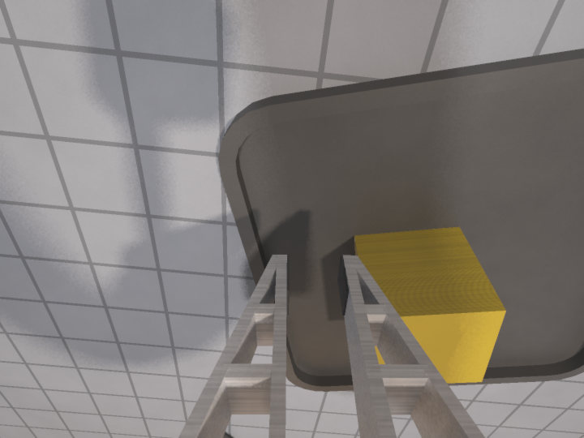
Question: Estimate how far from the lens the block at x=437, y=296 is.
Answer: about 14.2 cm

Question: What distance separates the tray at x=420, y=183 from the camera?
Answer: about 16 cm

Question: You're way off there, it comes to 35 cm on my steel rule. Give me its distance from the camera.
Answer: 35 cm

